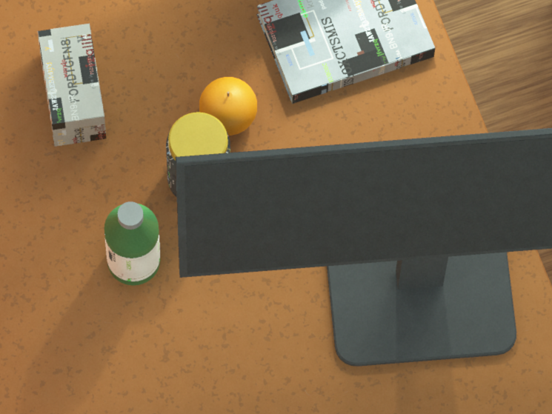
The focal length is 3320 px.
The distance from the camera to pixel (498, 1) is 4.97 meters.
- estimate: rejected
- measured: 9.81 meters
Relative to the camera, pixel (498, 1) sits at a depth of 9.81 meters.
